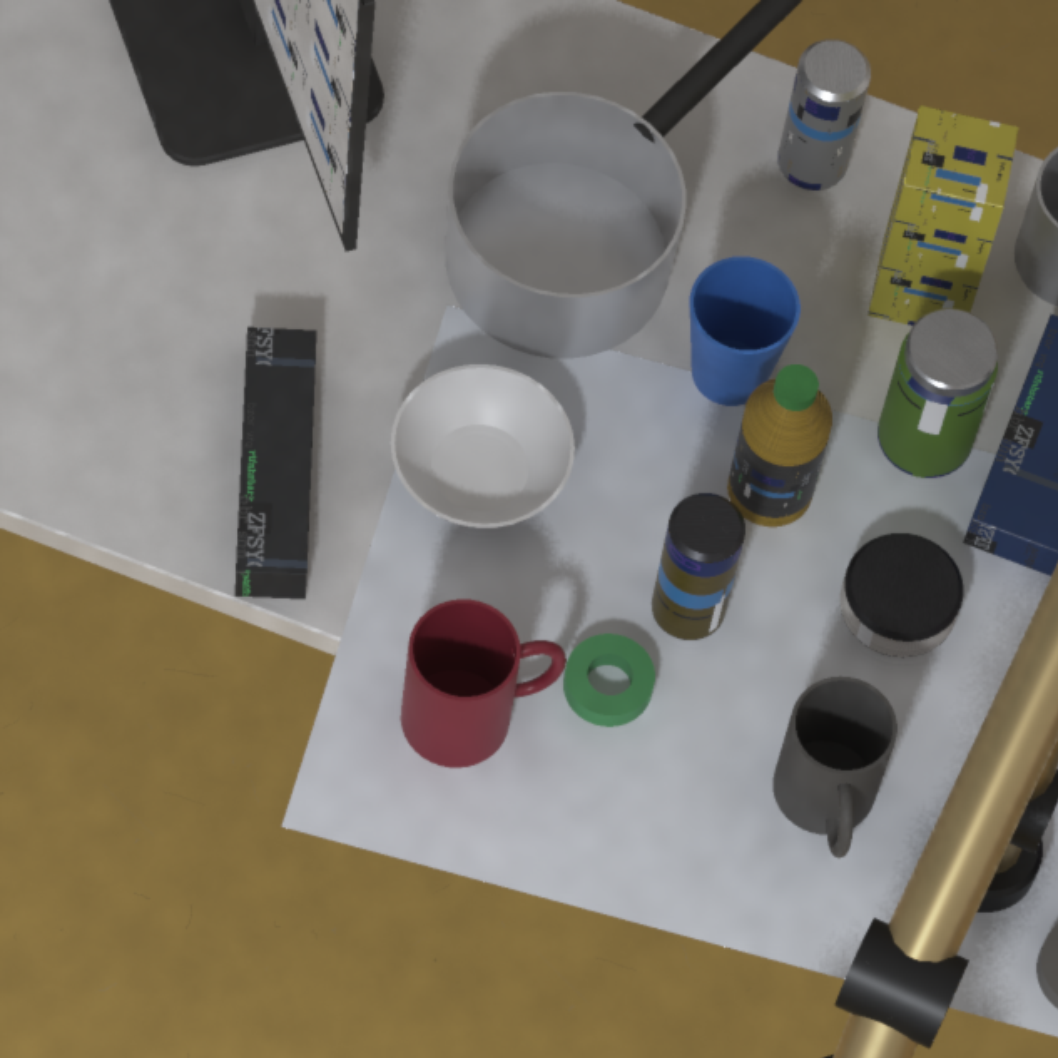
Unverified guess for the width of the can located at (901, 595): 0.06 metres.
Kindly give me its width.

The span of the can located at (901, 595) from edge to edge is 0.08 metres.

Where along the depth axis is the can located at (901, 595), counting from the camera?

The can located at (901, 595) sits 3.36 metres from the camera.

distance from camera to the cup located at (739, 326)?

Relative to the camera, the cup located at (739, 326) sits at a depth of 3.45 metres.

